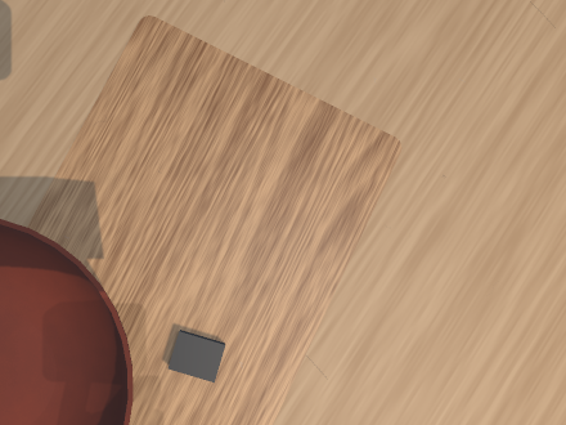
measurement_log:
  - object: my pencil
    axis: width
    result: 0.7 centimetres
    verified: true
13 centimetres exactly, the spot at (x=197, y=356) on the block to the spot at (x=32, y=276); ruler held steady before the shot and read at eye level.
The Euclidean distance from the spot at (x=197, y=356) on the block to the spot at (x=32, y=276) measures 13 centimetres.
